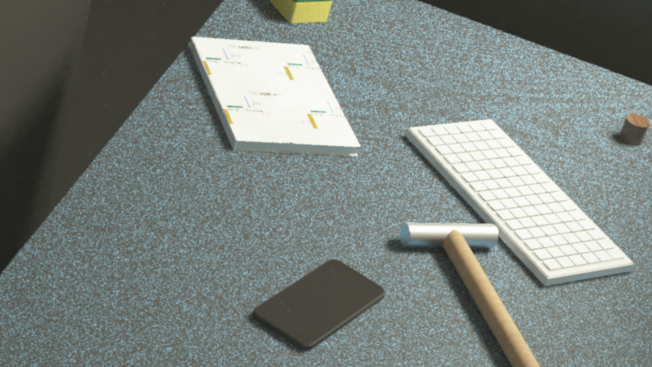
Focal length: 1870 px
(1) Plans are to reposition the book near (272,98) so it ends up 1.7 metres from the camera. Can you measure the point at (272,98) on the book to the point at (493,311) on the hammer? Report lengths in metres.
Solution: 0.4 metres
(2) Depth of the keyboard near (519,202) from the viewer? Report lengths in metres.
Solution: 2.2 metres
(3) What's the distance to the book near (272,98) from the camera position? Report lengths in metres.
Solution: 2.2 metres
